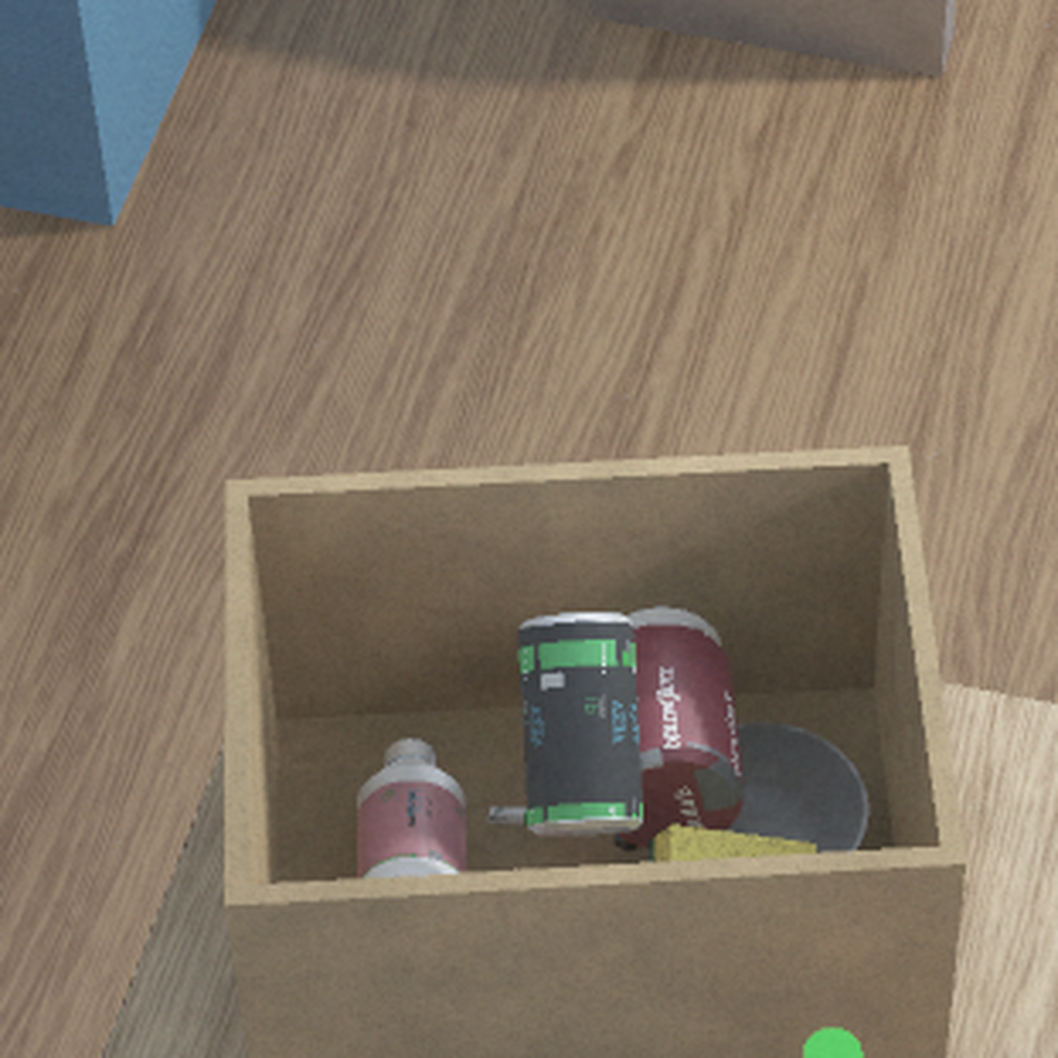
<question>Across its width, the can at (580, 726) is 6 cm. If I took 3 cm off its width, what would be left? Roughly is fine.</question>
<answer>3 cm</answer>
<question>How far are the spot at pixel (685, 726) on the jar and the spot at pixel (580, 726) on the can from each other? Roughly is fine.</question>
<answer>8 cm</answer>
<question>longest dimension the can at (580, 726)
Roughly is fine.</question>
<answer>12 cm</answer>
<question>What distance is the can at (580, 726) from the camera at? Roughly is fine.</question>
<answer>211 cm</answer>
